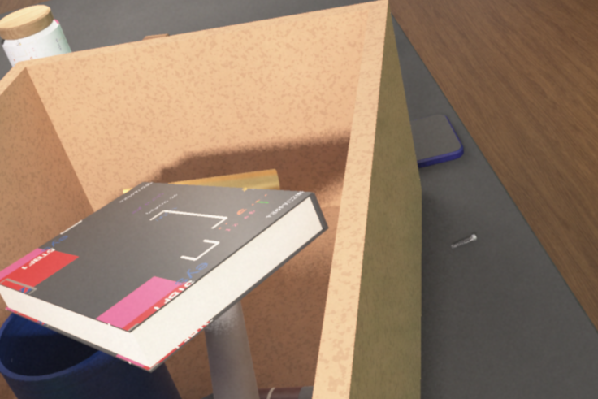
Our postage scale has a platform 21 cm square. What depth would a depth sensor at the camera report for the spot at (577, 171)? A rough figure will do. 167 cm
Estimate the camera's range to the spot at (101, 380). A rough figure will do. 42 cm
